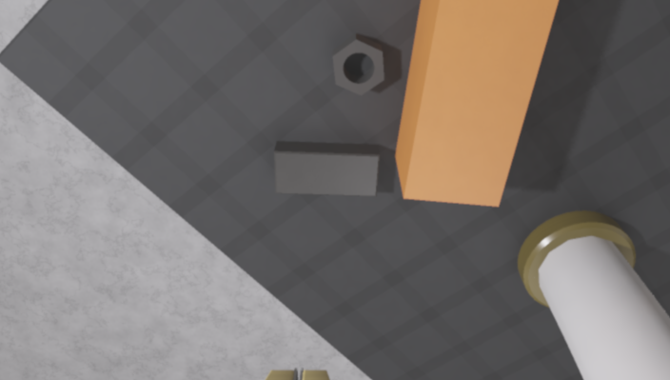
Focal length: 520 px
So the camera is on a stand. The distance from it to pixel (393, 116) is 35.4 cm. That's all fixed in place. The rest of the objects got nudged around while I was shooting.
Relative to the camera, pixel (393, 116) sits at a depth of 35.4 cm.
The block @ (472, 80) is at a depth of 28 cm.
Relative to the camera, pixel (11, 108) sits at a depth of 105.6 cm.
